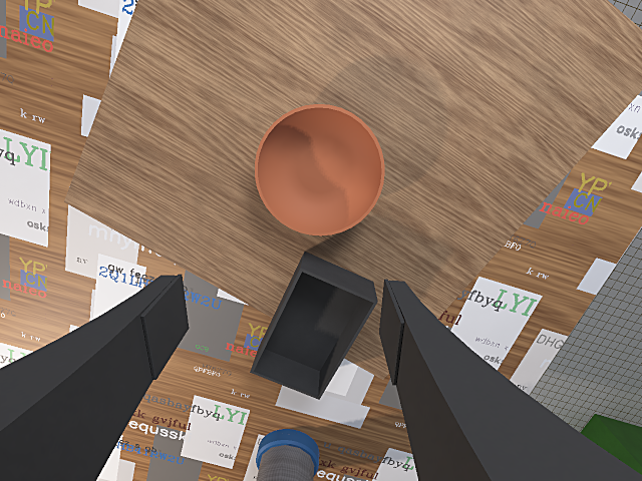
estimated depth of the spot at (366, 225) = 37.5 cm
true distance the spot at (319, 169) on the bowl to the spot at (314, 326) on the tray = 19.2 cm
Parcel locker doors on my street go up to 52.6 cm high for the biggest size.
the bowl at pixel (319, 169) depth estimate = 35.3 cm
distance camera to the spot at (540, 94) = 32.4 cm
